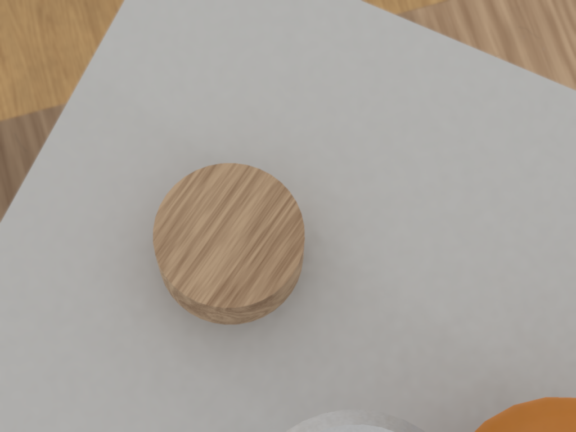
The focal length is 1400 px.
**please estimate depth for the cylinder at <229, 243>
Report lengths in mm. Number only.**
434

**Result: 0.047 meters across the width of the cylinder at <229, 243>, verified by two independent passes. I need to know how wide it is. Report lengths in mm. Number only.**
47

